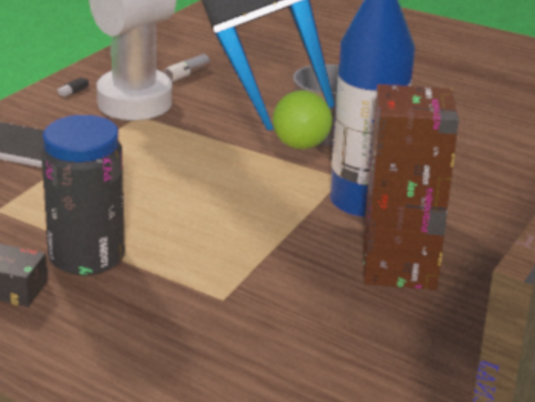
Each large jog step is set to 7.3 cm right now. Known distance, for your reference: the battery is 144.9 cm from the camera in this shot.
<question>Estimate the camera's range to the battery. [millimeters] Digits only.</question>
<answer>1449</answer>
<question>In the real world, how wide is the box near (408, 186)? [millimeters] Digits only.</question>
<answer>75</answer>
